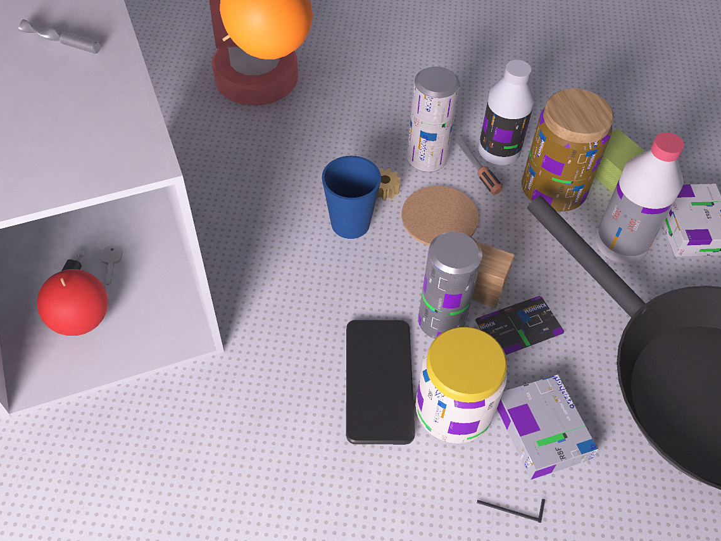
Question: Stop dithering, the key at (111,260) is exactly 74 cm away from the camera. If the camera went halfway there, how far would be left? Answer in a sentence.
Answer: That comes to 37 cm.

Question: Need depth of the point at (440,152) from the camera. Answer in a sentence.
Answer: The distance between the lens and the point at (440,152) is 80.2 cm.

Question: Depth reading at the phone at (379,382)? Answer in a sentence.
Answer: Relative to the camera, the phone at (379,382) sits at a depth of 67.4 cm.

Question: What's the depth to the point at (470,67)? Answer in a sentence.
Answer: The range from the camera to the point at (470,67) is 92.4 cm.

